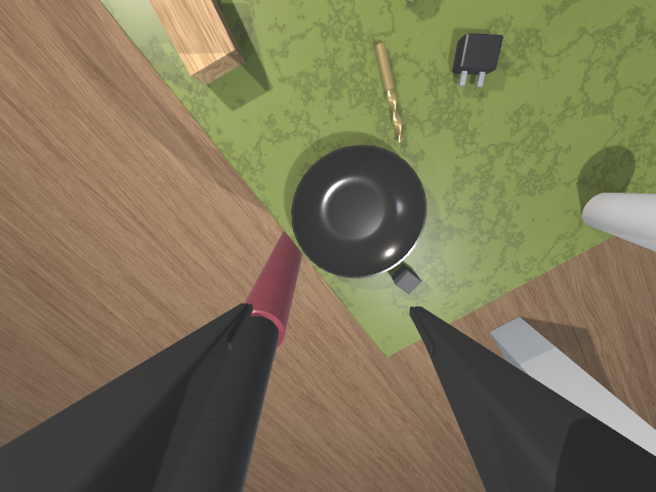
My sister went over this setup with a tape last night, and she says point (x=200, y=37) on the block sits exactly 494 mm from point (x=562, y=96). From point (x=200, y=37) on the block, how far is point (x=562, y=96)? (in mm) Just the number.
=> 494
